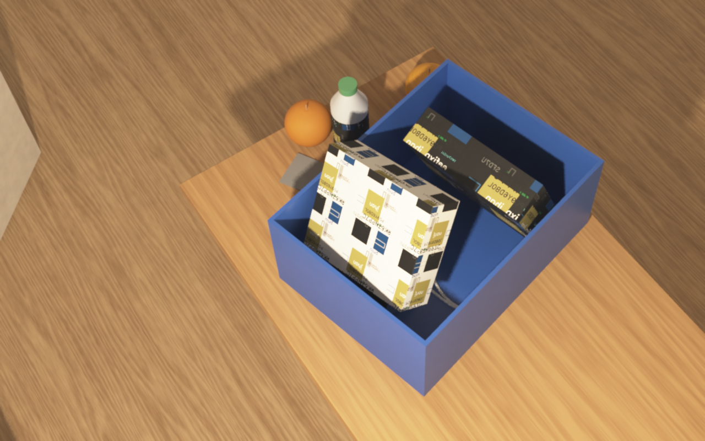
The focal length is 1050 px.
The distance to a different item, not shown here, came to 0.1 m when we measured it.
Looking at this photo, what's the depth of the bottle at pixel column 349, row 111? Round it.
1.7 m
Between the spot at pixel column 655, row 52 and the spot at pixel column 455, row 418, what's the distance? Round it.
1.6 m
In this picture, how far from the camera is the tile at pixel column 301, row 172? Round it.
1.8 m
